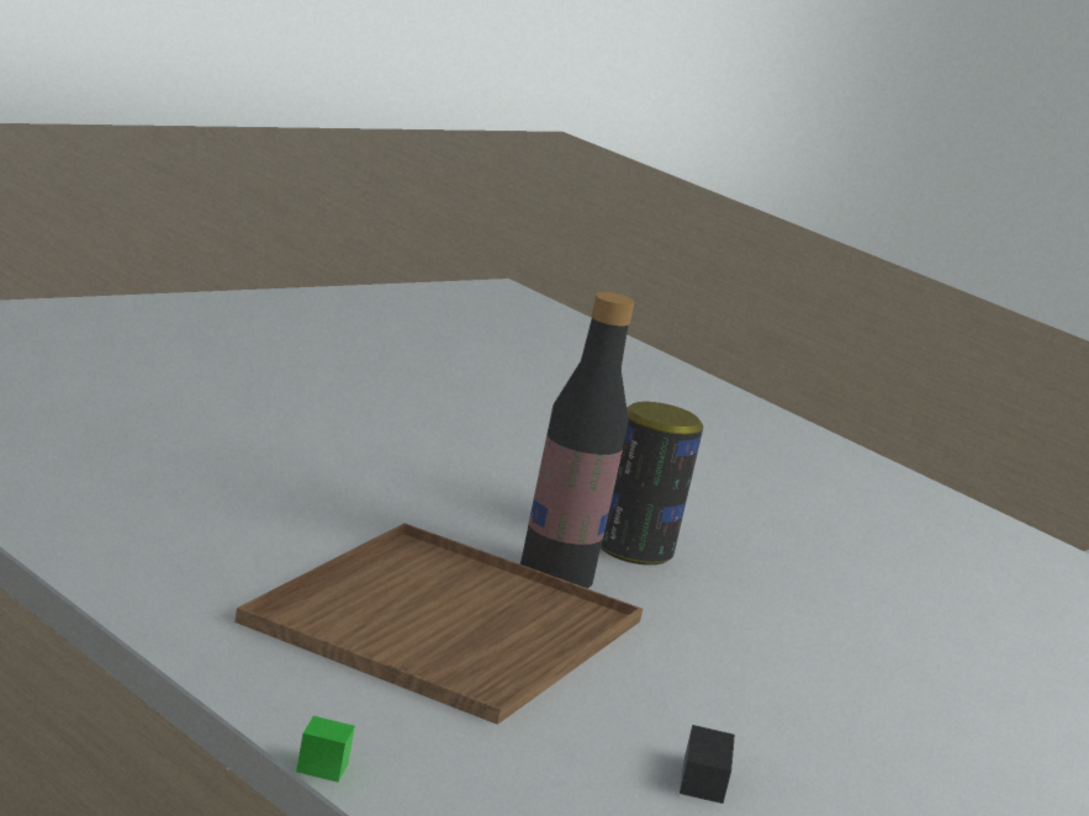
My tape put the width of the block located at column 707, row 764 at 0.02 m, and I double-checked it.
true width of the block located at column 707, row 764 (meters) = 0.02
